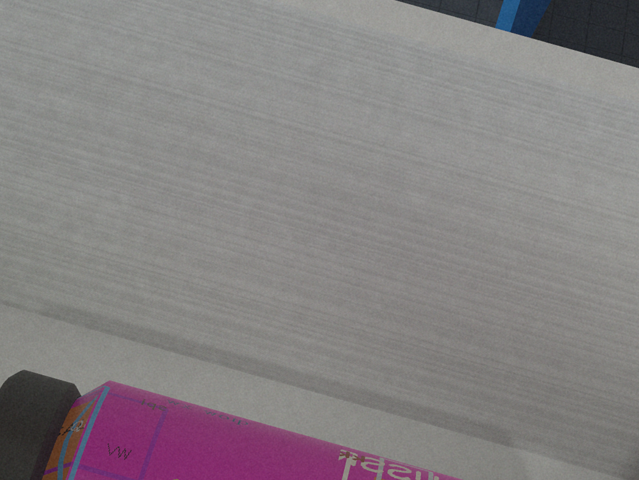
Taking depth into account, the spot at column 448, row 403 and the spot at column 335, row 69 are 10.5 cm apart.
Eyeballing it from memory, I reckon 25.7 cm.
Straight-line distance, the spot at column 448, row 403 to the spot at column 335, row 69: 10.5 cm.
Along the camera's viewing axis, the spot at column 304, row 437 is 45.3 cm out.
